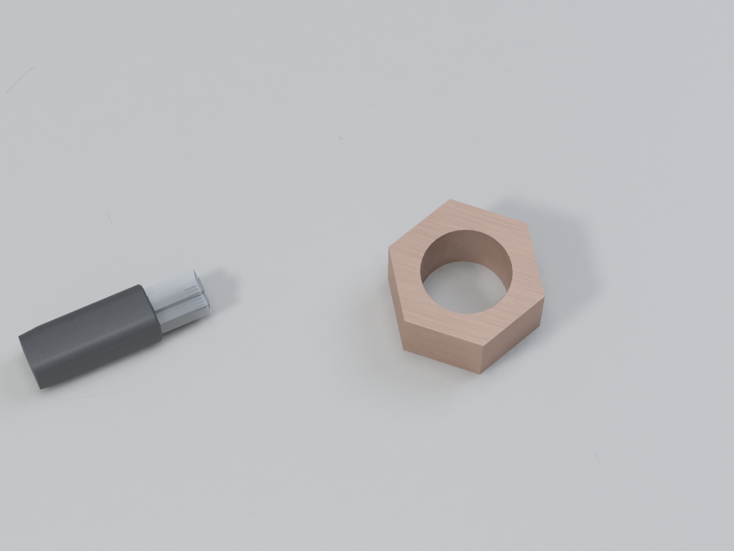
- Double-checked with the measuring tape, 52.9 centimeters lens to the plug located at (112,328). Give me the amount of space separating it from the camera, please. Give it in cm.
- 52.9 cm.
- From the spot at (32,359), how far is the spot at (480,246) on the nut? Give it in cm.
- I get 10.3 cm.
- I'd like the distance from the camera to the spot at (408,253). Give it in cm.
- 53.1 cm from the camera.
